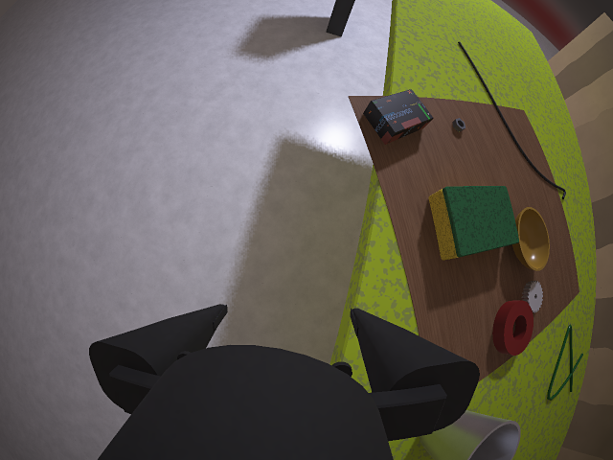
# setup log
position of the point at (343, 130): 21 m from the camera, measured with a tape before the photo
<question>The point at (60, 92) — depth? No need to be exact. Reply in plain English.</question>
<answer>That's 0.87 m.</answer>
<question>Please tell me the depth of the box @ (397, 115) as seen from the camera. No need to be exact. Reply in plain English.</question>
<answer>Estimated at 0.25 m.</answer>
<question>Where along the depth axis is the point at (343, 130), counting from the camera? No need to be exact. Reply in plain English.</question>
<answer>It looks closer to 1.06 m, so I'd double-check that 21 m.</answer>
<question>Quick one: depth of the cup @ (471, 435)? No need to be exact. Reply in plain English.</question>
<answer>Somewhere near 0.15 m.</answer>
